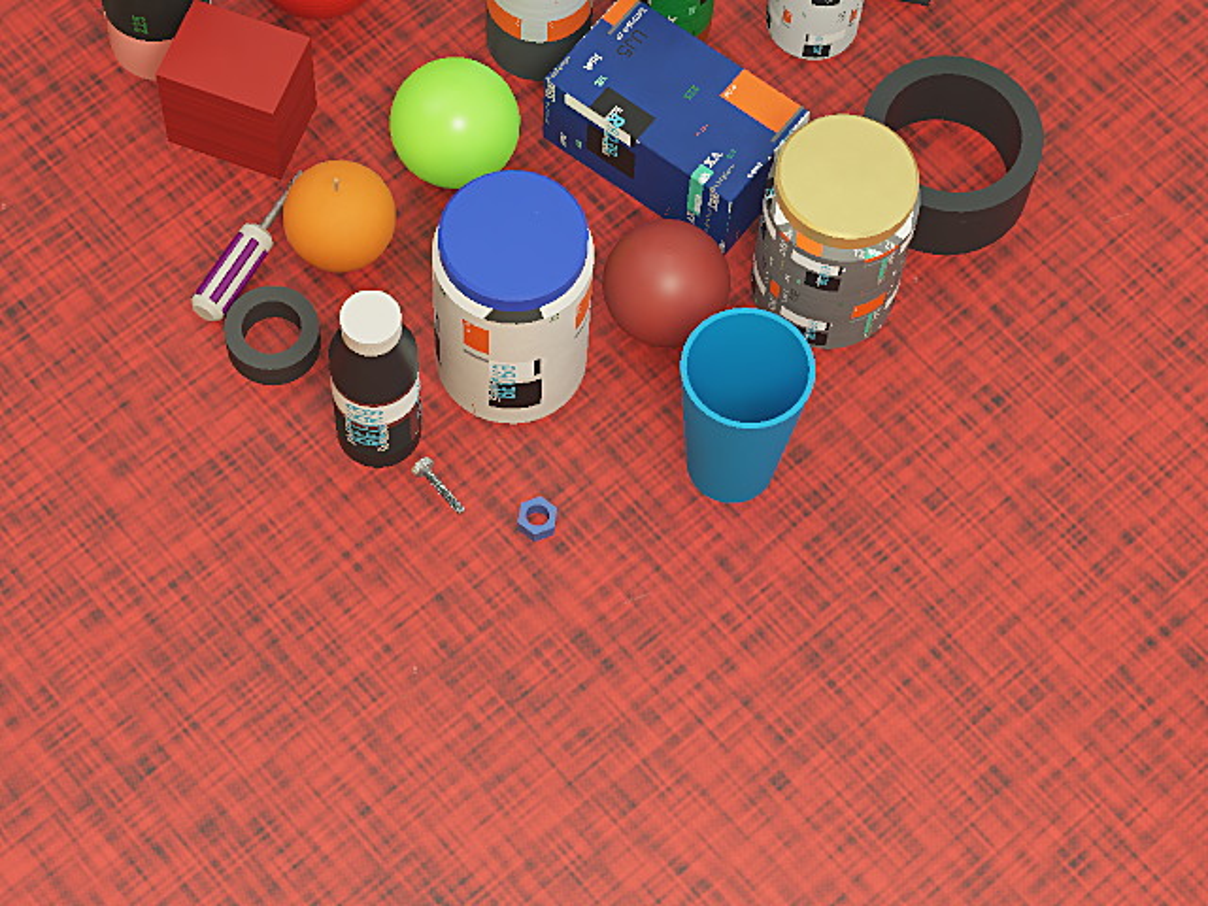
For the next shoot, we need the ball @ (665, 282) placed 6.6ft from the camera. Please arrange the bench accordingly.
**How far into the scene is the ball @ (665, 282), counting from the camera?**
4.9ft

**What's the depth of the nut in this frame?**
5ft

